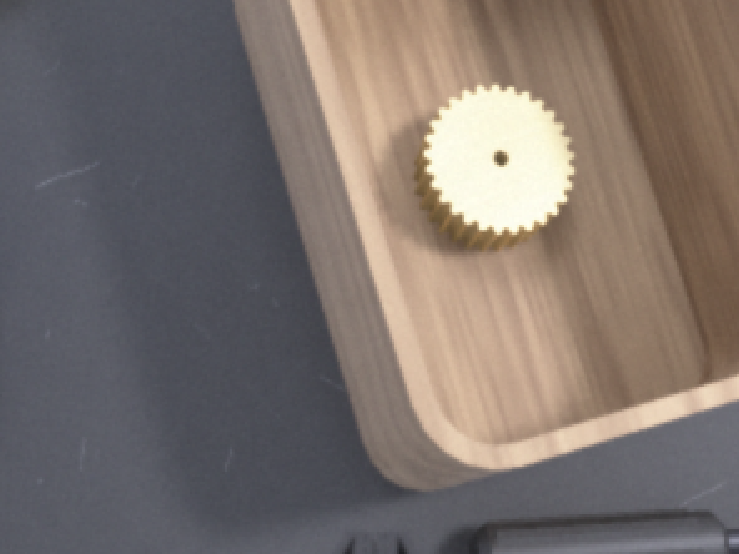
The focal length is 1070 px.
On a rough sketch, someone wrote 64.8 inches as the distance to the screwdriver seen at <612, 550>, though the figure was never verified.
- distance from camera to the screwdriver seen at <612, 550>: 12.1 inches
